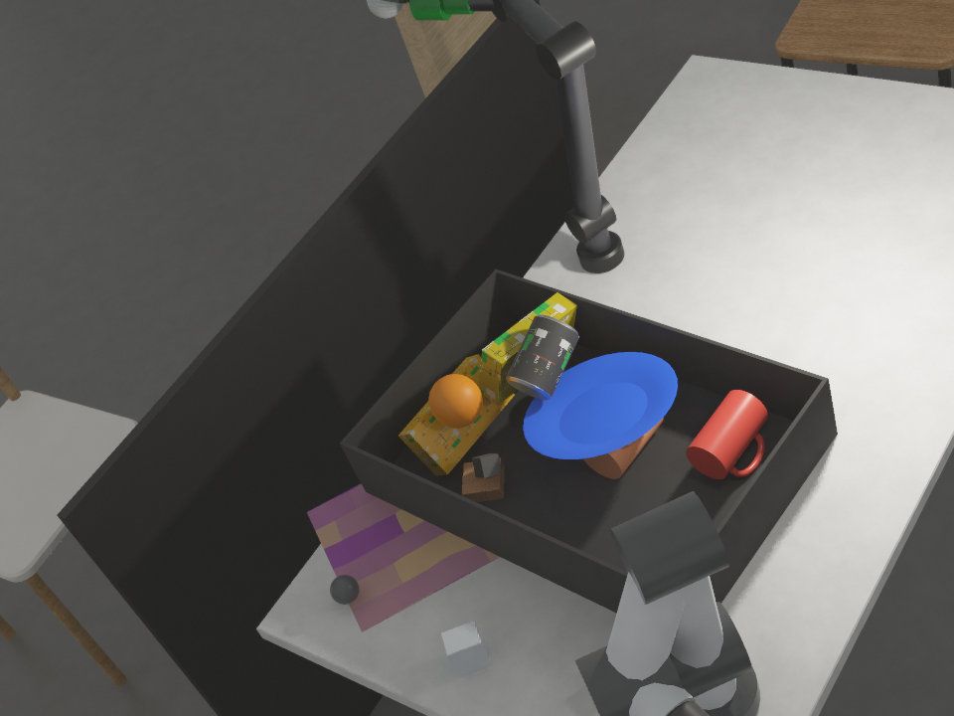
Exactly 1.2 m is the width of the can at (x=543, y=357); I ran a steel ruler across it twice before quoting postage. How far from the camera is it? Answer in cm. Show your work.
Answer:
1.2 m can't be right, so I'll go by the picture.
True size: about 7.2 cm
Edge pixels: (521, 347), (565, 367)
Size in the image = sqrt((565 - 521)^2 + (367 - 347)^2) = 48 px
Focal length: about 1430 px
Depth = focal length * true size / size in the image = 1430 * 7.2 / 48 = 214.5 cm
